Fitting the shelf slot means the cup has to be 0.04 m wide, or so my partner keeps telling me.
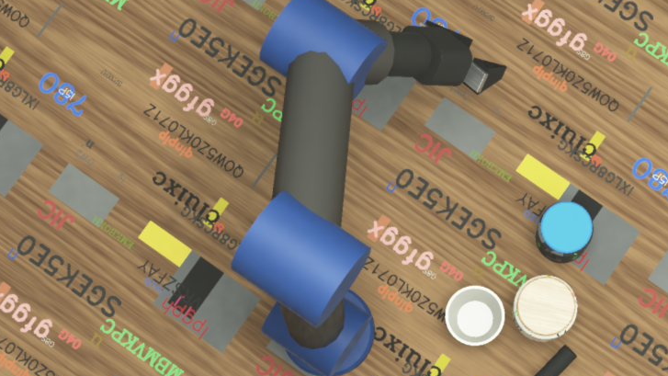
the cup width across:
0.07 m
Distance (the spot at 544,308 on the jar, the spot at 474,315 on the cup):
0.14 m
